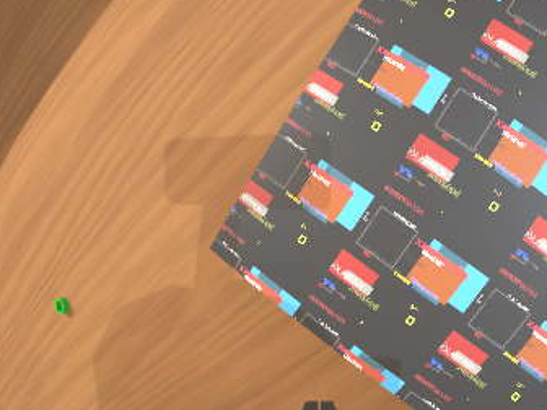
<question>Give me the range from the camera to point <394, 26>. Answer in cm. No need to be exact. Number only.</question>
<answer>16</answer>
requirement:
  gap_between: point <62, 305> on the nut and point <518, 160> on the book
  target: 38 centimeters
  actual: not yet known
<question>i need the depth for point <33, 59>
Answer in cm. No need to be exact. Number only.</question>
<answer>28</answer>
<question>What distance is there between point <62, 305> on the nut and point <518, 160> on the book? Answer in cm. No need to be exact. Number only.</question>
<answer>26</answer>
